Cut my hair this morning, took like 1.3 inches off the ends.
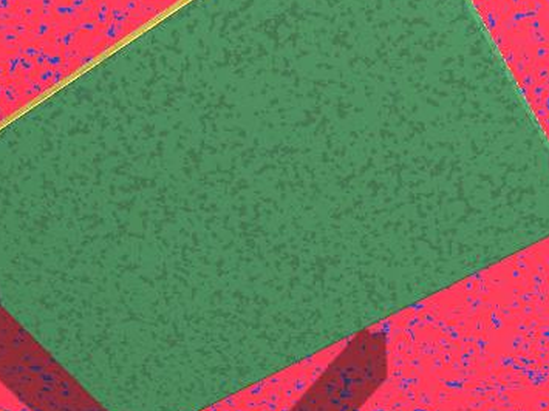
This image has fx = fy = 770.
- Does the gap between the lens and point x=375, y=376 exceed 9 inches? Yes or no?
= No.
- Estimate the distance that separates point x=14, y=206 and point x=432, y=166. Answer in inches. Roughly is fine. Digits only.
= 3
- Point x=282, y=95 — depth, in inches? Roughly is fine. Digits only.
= 5
